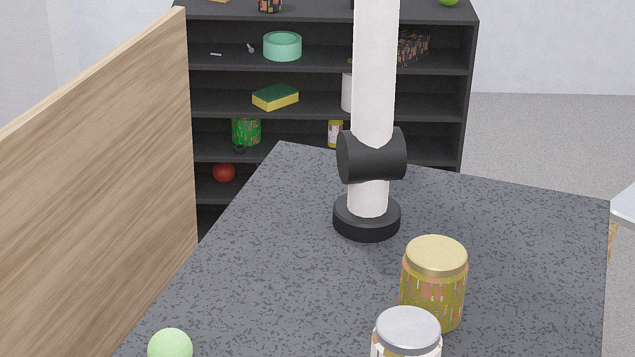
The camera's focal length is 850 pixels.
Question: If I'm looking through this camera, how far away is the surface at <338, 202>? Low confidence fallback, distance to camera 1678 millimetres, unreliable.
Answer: Roughly 1365 millimetres.

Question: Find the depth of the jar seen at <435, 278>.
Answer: Roughly 1101 millimetres.

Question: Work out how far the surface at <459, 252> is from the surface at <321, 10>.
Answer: Roughly 1299 millimetres.

